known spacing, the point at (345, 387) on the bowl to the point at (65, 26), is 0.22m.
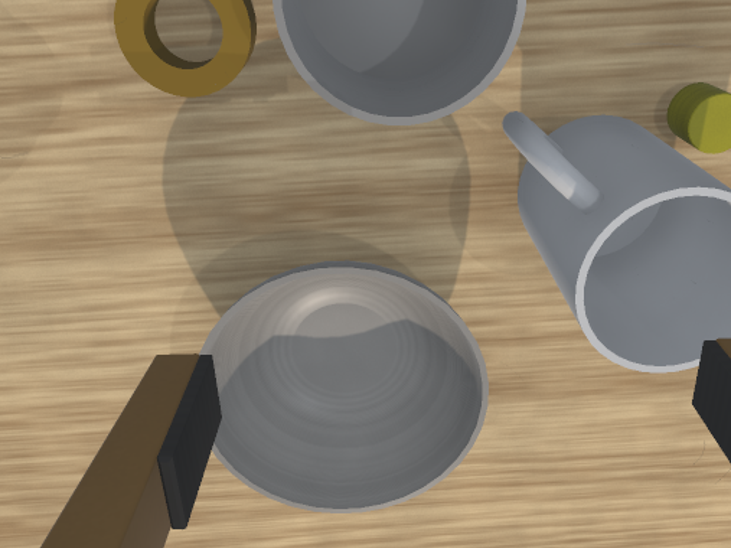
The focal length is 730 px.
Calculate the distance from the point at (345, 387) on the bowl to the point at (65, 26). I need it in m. 0.22m
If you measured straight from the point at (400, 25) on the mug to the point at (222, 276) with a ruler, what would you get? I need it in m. Straight line: 0.151m.
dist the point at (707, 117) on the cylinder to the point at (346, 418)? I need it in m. It comes to 0.236m.
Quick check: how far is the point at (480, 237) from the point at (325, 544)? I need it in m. 0.223m
